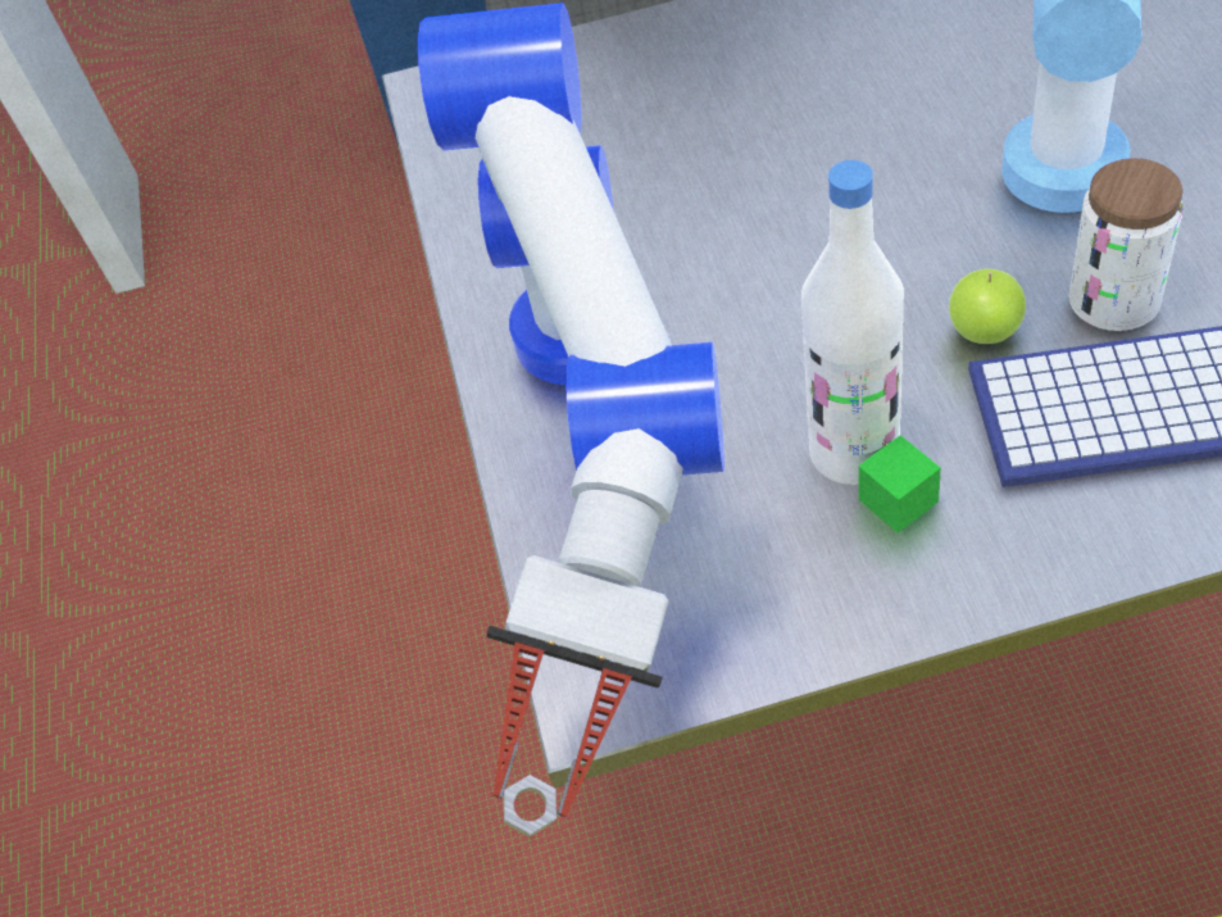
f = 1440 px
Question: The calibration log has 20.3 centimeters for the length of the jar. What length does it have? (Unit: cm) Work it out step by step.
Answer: Actual size ~ 20.3 cm (given)
So the length is 20.3 cm.
